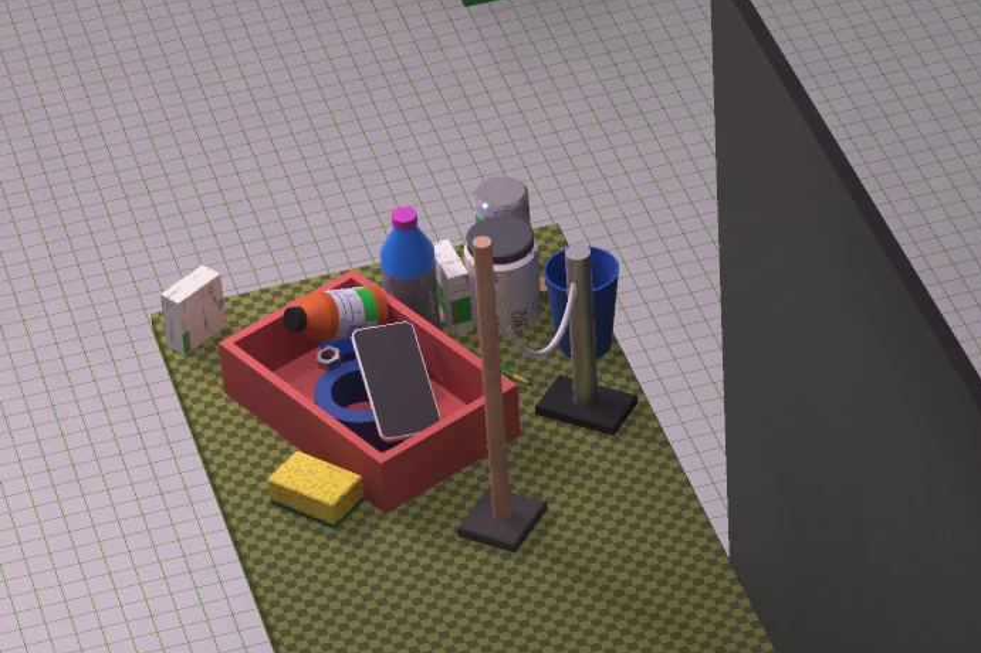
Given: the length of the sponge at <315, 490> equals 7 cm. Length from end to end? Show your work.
True size ≈ 7.0 cm (from the question)
Answer: 7.0 cm
